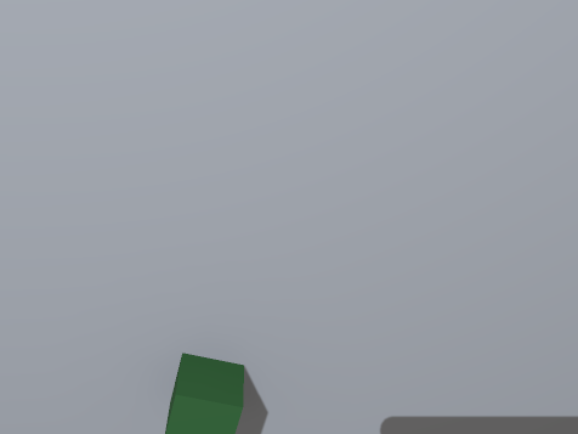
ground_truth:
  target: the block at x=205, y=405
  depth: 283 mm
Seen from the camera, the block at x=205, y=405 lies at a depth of 283 mm.
